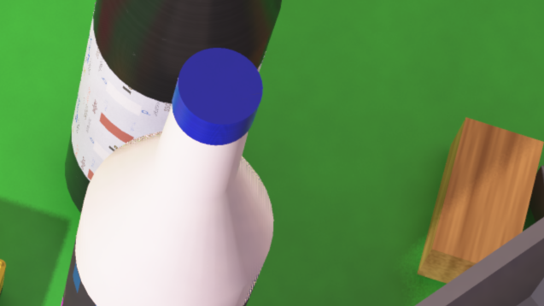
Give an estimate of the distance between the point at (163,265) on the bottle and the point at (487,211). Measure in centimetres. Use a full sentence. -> The vector from the point at (163,265) on the bottle to the point at (487,211) has a length of 26.8 centimeters.
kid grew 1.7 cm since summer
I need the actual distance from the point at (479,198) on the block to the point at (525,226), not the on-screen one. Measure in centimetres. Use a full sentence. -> The segment joining the point at (479,198) on the block and the point at (525,226) has a length of 4.7 centimeters.
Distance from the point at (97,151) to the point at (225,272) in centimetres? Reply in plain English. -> Straight-line distance, the point at (225,272) to the point at (97,151): 17.1 centimeters.
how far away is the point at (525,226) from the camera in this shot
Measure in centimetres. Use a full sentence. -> Along the camera's viewing axis, the point at (525,226) is 112.5 centimeters out.
